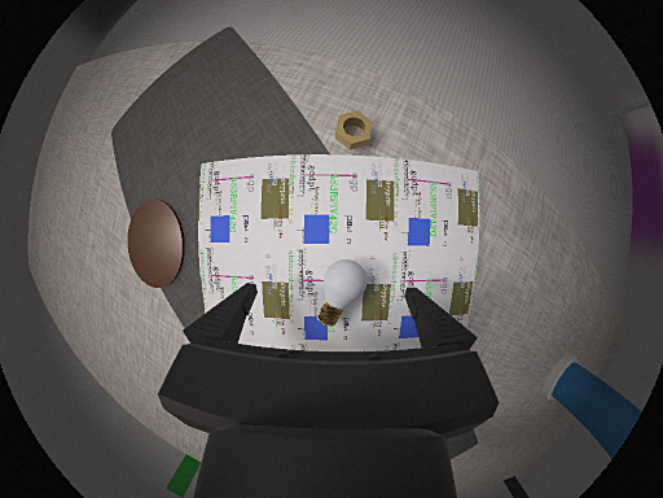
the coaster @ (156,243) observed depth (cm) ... 16.1
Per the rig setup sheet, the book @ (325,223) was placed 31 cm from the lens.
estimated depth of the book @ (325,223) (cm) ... 31
